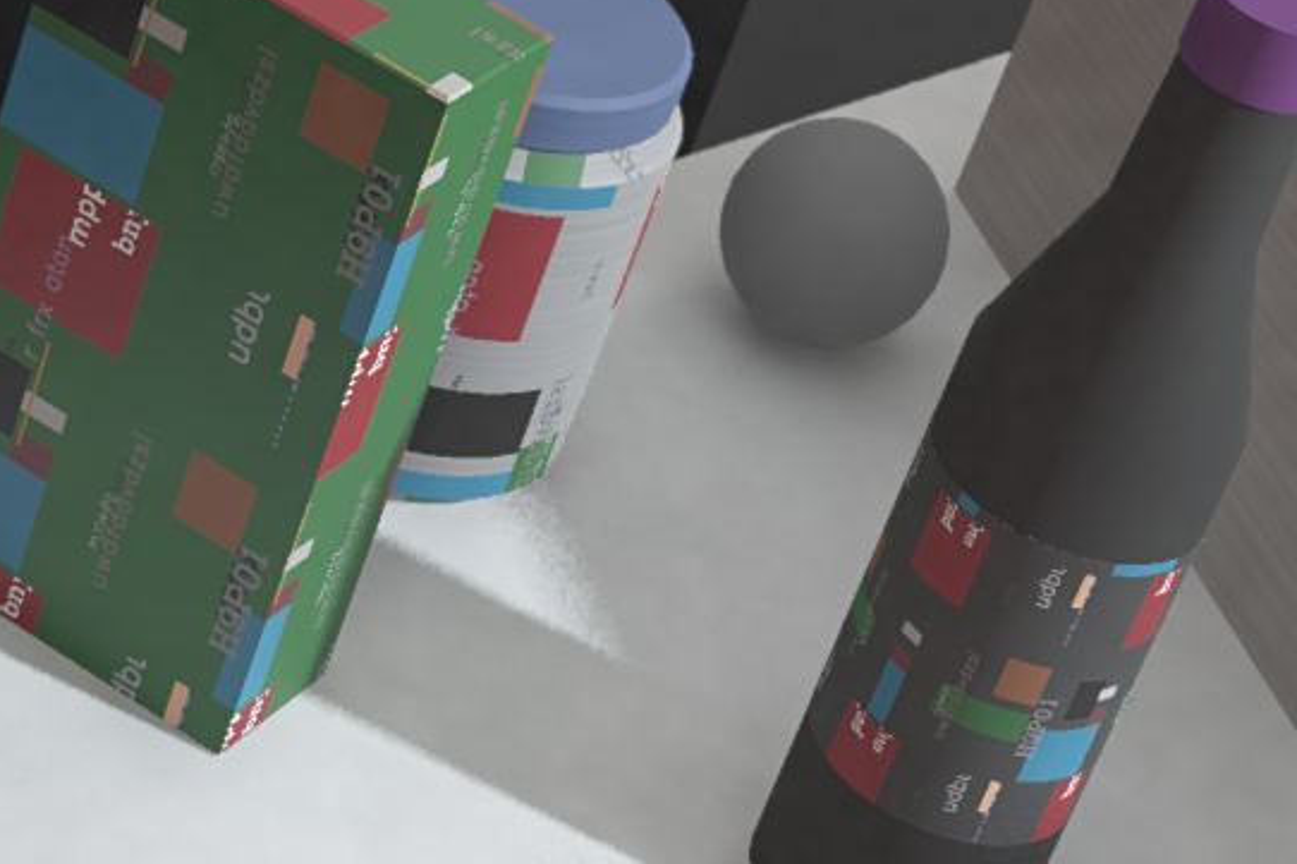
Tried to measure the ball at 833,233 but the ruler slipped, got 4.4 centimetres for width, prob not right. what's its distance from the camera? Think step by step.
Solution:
Real size: about 5.7 cm
Edge pixels: (719, 232), (948, 232)
Size in pixels = 948 - 719 = 229 px
Focal length: about 4900 px
Depth = focal length * real size / size in pixels = 4900 * 5.7 / 229 = 122.0 cm
